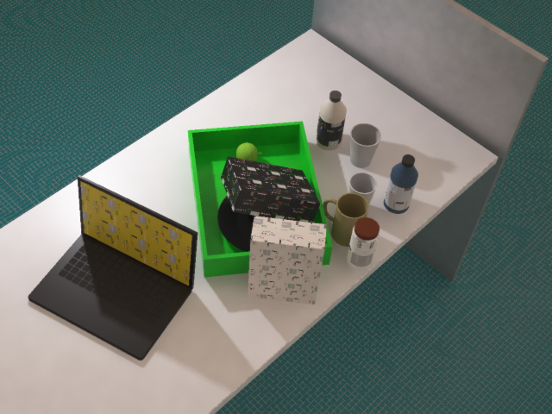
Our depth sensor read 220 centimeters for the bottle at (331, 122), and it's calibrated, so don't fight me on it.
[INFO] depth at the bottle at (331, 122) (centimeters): 220
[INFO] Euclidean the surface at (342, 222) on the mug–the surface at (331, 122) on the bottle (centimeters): 32
